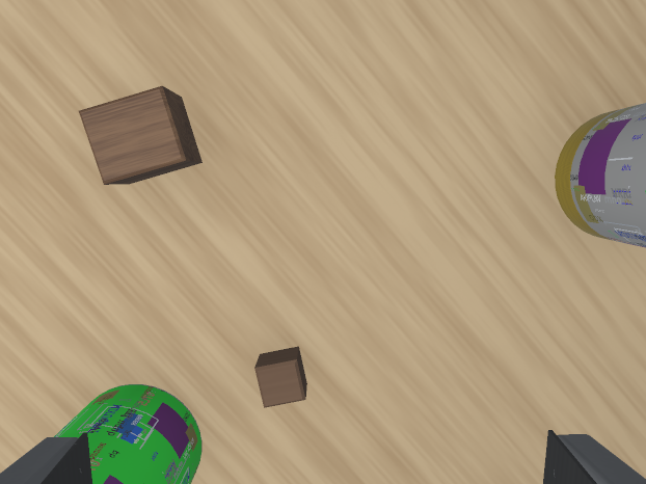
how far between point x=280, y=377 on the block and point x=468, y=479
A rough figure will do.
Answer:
0.12 m
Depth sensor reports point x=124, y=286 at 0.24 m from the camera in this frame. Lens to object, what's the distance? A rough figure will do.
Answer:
0.24 m
